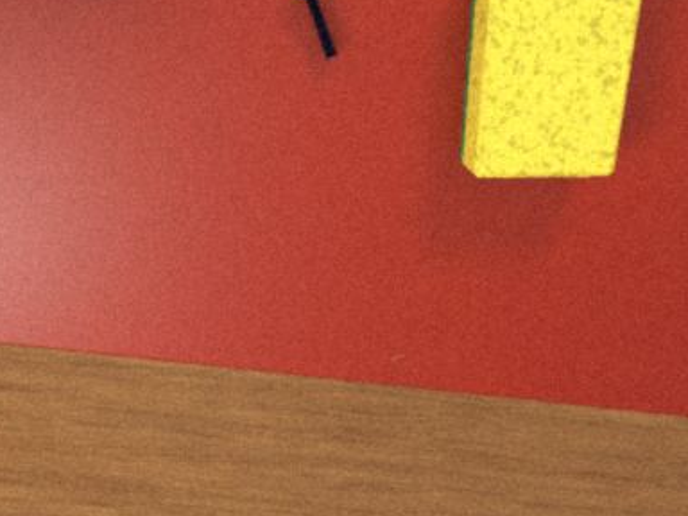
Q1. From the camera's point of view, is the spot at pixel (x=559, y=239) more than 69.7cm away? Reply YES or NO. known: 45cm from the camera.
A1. NO

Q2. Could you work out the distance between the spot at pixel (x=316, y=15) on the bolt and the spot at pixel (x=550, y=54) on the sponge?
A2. Straight line: 11.9cm.

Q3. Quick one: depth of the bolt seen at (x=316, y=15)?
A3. The depth is 39cm.

